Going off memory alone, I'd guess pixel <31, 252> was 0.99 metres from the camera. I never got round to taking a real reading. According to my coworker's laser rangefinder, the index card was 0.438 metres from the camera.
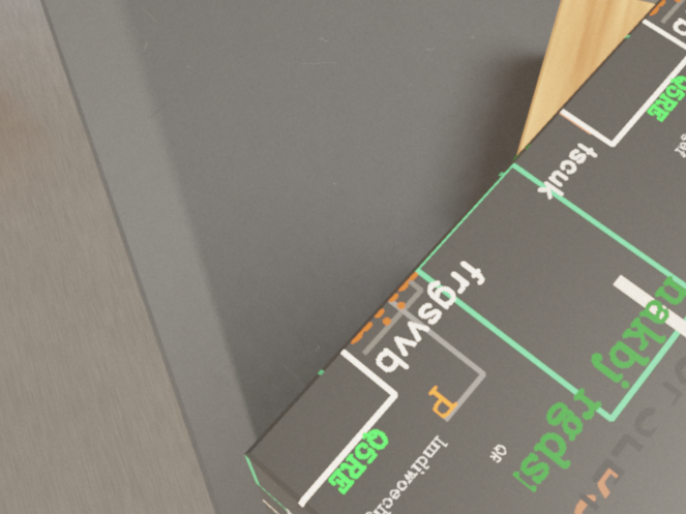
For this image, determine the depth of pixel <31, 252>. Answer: 1.255 metres
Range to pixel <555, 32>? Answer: 0.39 metres
